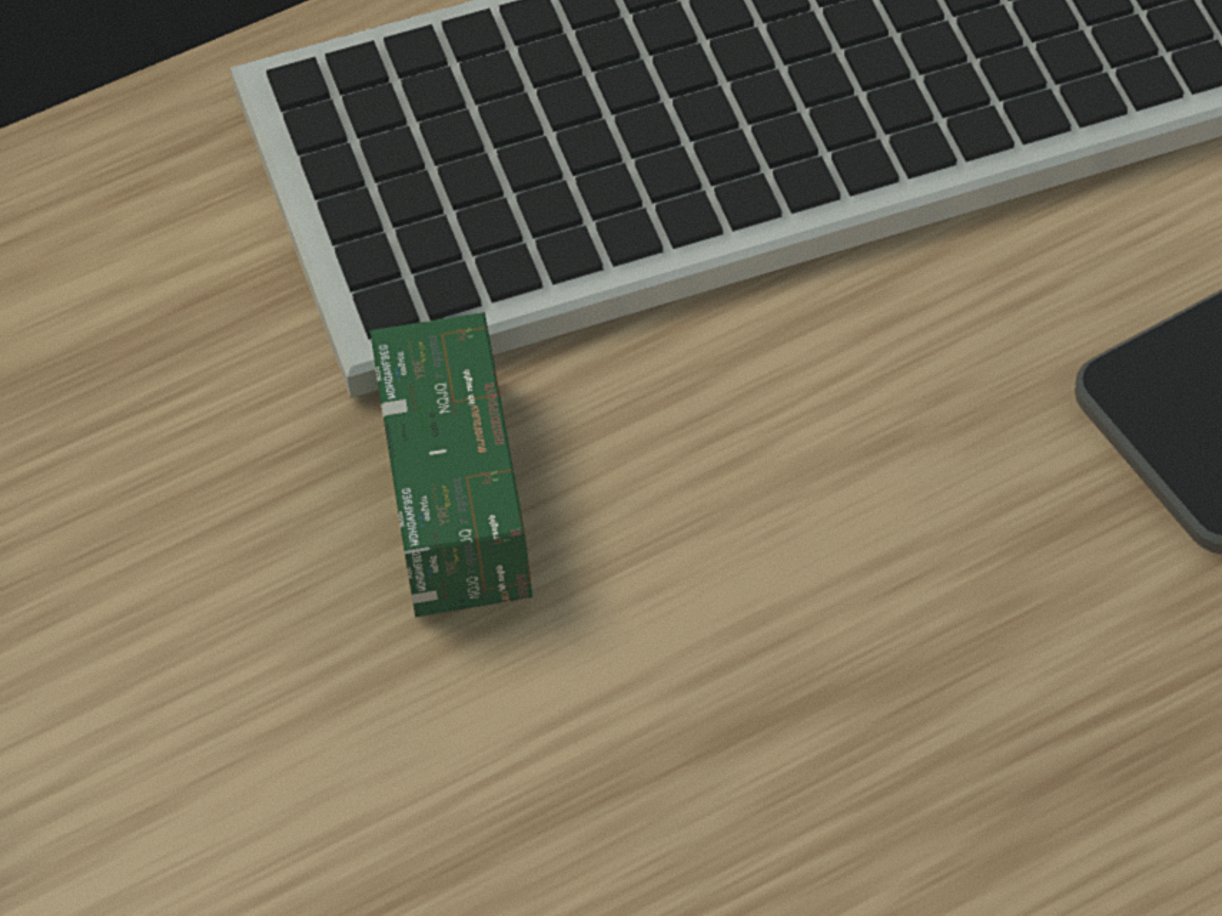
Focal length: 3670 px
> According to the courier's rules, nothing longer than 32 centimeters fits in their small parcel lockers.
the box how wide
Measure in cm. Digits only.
3.3
